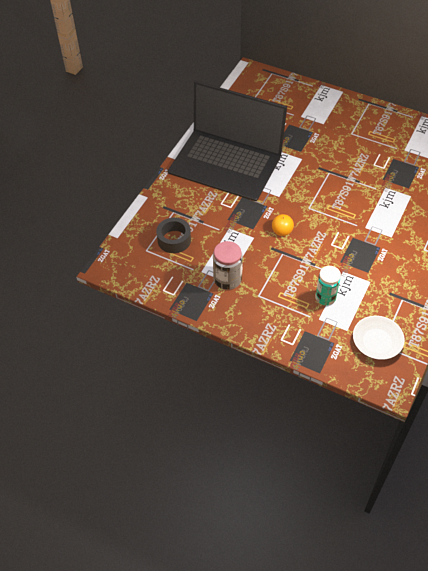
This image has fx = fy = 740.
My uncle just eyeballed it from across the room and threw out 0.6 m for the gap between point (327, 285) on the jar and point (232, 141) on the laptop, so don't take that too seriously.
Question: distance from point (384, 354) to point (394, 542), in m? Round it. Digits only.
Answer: 0.8

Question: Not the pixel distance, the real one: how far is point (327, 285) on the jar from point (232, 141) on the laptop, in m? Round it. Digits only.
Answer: 0.7

